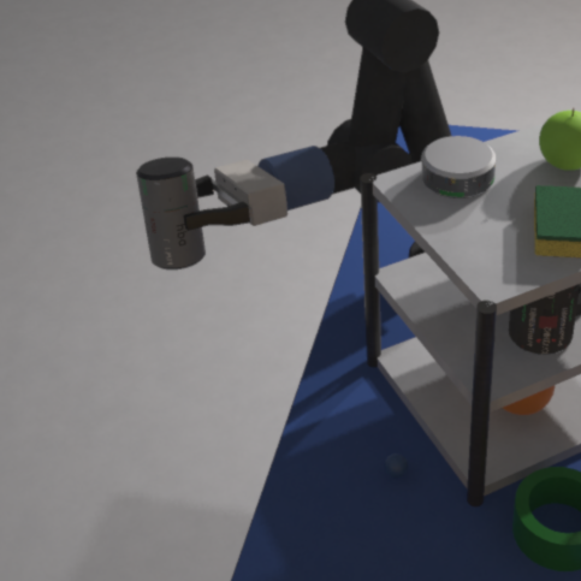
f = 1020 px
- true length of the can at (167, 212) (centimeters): 13.3
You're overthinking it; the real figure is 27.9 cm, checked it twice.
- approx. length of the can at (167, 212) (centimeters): 27.9
